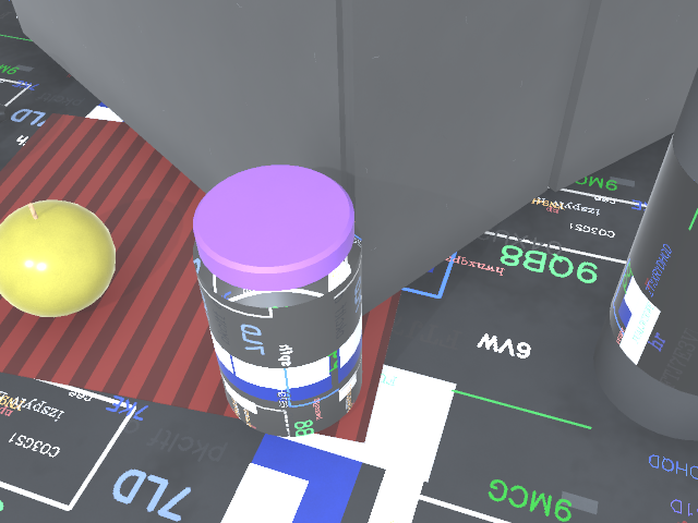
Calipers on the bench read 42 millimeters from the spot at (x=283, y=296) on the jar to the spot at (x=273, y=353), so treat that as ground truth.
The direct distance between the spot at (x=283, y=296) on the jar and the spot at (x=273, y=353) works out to 42 millimeters.
